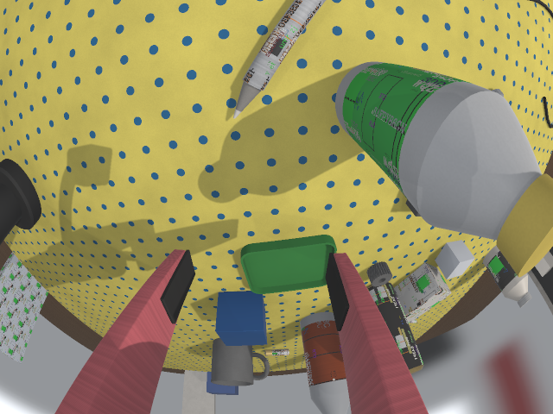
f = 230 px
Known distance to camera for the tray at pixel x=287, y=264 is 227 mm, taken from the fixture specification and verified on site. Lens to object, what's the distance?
227 mm

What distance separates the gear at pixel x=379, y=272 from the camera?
237 mm

